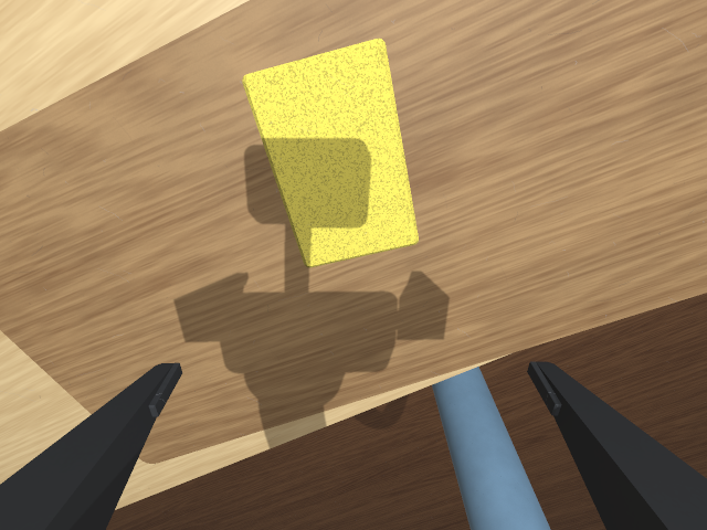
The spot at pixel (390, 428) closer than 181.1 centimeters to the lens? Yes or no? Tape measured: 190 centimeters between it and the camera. no
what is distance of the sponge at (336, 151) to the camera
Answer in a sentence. Seen from the camera, the sponge at (336, 151) lies at a depth of 21.6 centimeters.
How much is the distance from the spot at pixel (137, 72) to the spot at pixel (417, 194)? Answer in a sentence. From the spot at pixel (137, 72) to the spot at pixel (417, 194) it is 19 centimeters.
